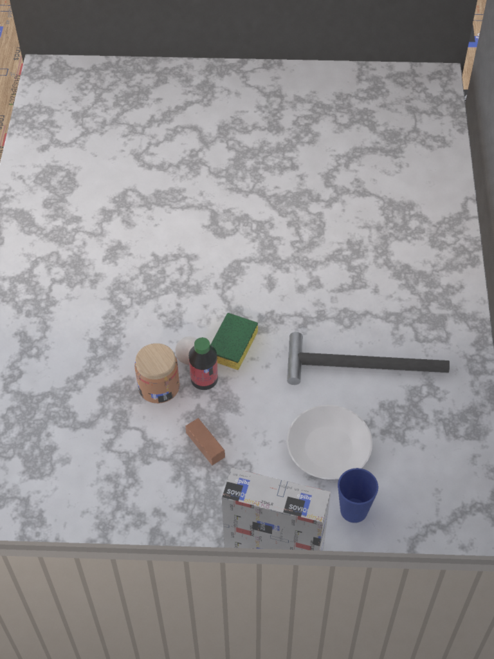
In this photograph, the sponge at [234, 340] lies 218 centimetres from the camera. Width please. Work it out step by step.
Depth ≈ 218.0 cm (as stated)
Edge pixels: (216, 332), (249, 348)
Size in the image = √((249 − 216)² + (348 − 332)²) = 37 px
Focal length ≈ 1090 px
Real size = depth × size in the image / focal length = 218.0 × 37 / 1090 = 7.4 cm
